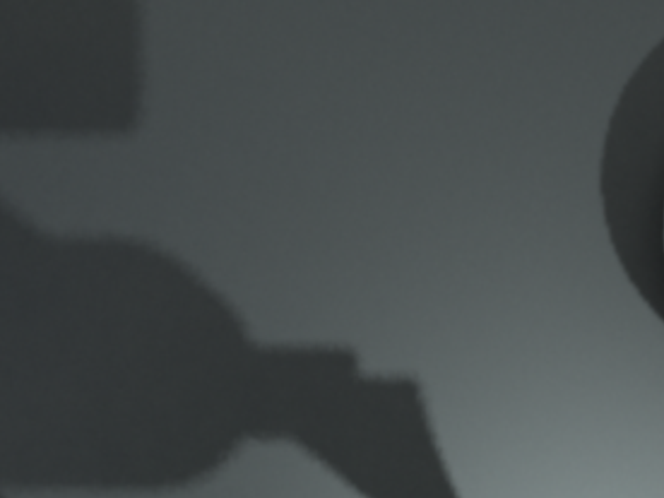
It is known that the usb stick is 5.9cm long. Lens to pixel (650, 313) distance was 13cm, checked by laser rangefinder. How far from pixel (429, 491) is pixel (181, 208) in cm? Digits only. 6.4
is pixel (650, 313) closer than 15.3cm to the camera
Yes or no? Yes.
